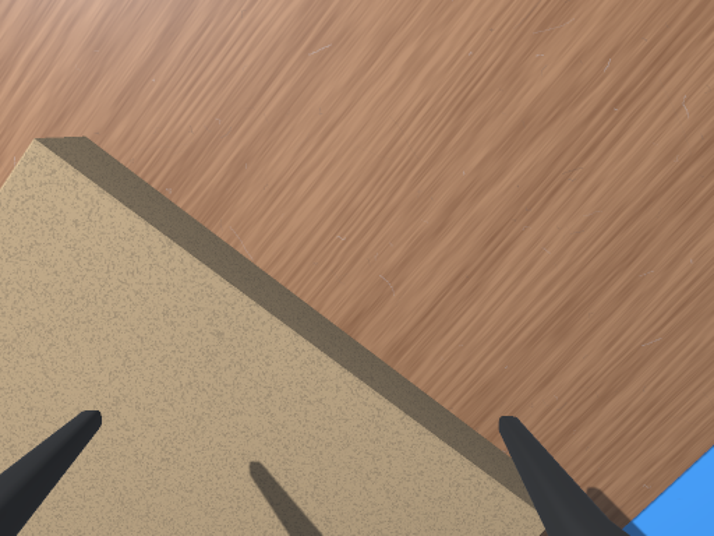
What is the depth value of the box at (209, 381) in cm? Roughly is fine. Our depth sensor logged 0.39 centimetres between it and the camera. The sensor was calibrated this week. That 0.39 centimetres doesn't fit this picture. I'd estimate 19 centimetres.
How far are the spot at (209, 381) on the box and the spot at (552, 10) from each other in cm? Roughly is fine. 18 centimetres
